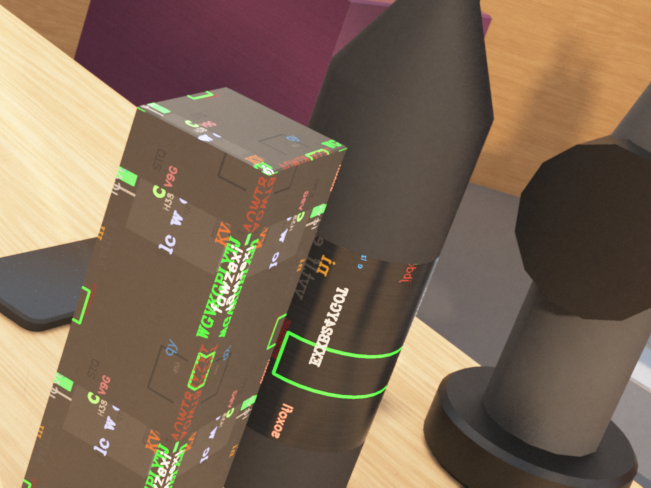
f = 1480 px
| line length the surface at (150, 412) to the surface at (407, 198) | 0.165 meters |
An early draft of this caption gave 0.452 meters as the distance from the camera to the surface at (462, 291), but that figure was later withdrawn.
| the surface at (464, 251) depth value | 4.014 meters |
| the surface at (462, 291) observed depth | 3.739 meters |
